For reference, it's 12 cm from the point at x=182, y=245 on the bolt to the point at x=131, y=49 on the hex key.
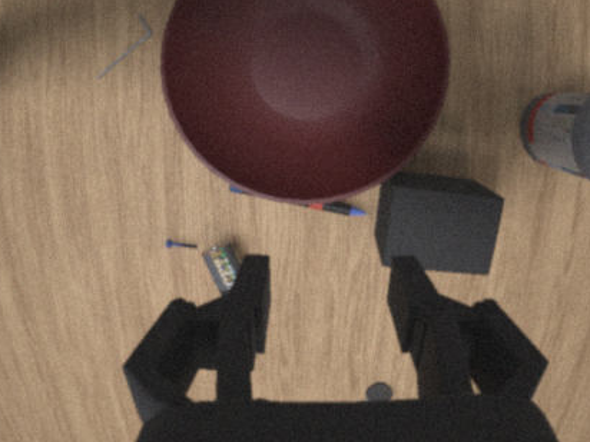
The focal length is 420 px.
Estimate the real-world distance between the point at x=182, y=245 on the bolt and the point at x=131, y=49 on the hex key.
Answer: 12 cm
